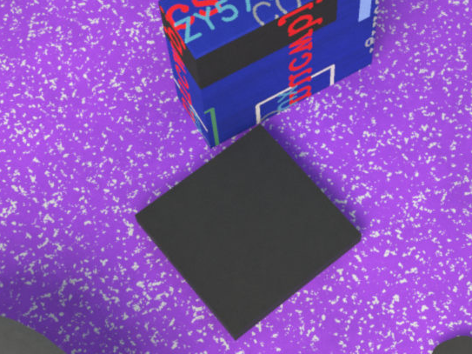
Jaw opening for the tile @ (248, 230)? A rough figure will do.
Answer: roughly 6cm
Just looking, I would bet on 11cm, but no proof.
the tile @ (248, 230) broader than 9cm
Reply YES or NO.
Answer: NO
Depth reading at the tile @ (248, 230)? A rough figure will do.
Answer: roughly 44cm
